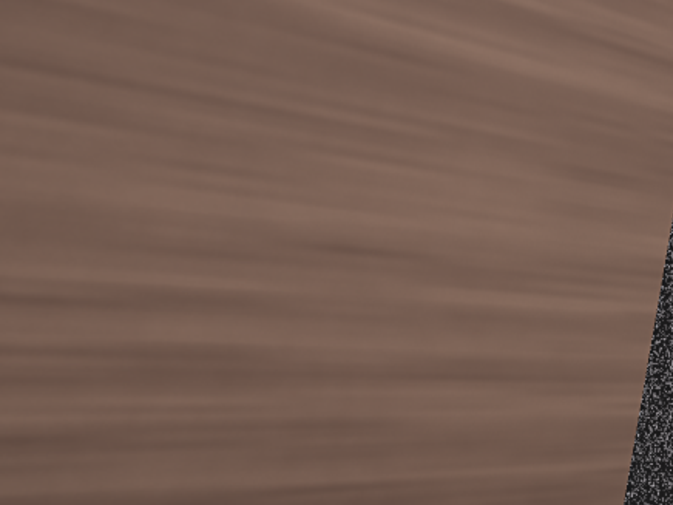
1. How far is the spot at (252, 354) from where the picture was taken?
about 5 inches
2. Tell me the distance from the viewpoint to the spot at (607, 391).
about 7 inches
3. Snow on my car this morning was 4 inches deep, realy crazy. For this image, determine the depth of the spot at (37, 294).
about 5 inches
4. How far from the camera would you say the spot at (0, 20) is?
about 5 inches
